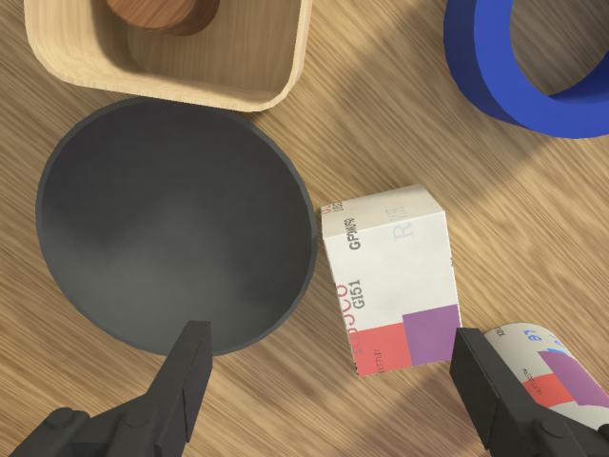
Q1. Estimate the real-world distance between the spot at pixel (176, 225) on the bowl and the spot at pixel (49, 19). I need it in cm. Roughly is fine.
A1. 13 centimeters.

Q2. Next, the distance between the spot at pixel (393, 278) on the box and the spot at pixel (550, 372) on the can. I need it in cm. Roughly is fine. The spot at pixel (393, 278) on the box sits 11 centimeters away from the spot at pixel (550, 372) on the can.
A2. 11 centimeters.

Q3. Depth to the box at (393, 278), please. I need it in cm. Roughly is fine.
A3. 24 centimeters.

